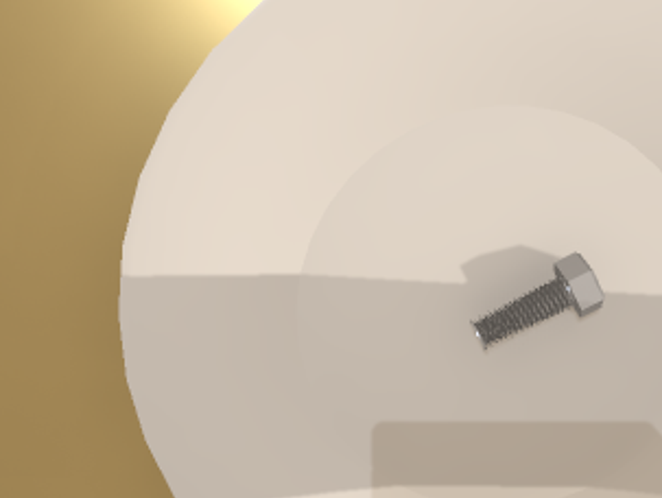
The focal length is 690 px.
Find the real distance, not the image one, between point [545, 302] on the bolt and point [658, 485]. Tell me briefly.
About 7.2 centimetres apart.
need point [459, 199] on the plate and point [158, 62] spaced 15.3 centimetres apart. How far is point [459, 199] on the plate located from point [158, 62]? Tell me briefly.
roughly 9.2 centimetres
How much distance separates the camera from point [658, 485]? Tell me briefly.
Estimated at 19.9 centimetres.
